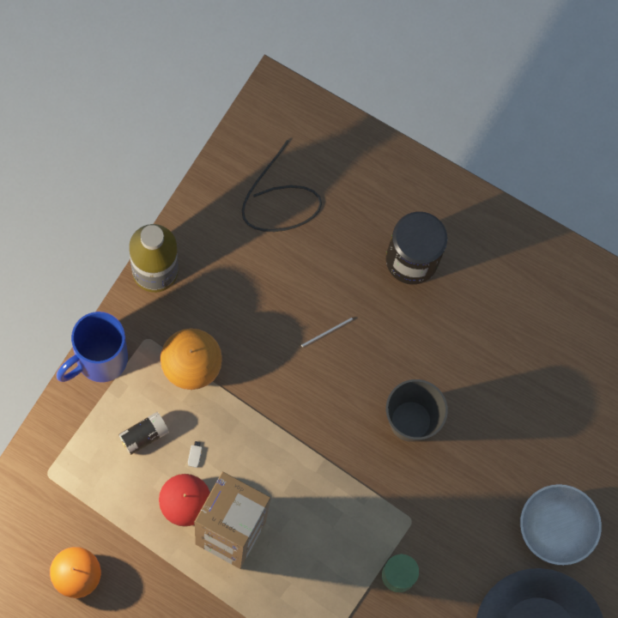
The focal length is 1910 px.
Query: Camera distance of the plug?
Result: The plug sits 2.6 meters from the camera.
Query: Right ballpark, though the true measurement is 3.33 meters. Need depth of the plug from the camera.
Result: Relative to the camera, the plug sits at a depth of 3.33 meters.
